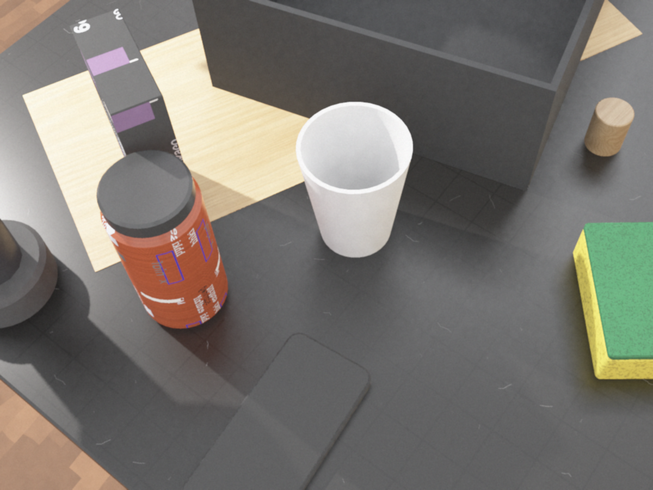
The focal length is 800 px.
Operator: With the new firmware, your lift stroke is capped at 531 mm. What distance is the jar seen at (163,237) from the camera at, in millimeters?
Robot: 504
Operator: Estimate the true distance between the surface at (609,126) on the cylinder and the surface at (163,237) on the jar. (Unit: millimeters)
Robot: 373
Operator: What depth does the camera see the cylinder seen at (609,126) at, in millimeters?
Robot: 647
